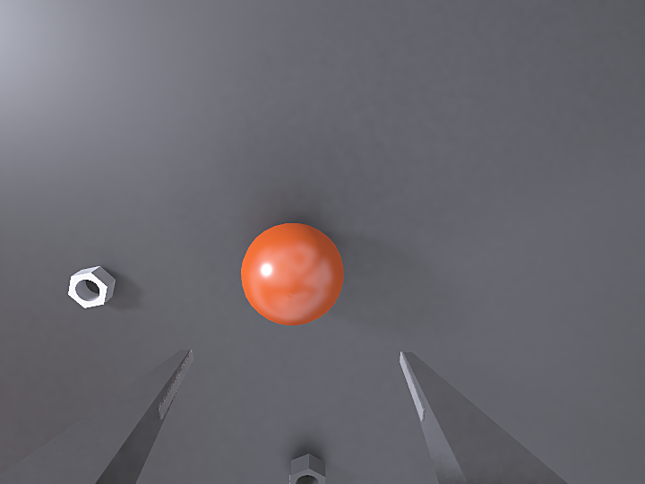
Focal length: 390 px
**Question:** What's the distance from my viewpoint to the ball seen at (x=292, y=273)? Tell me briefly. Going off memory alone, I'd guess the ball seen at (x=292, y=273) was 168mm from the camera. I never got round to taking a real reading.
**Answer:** Roughly 145mm.

